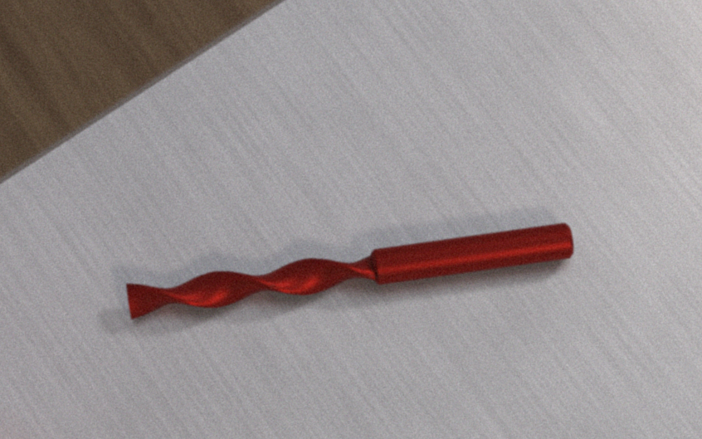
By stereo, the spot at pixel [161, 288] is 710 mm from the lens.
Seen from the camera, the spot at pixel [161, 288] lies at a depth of 710 mm.
